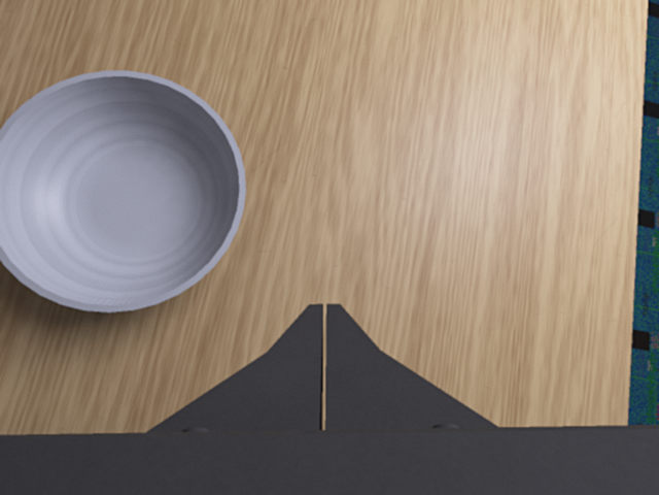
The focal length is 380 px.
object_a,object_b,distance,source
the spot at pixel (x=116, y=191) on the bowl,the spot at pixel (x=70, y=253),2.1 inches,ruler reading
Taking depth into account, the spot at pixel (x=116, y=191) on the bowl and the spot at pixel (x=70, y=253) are 2.1 inches apart.
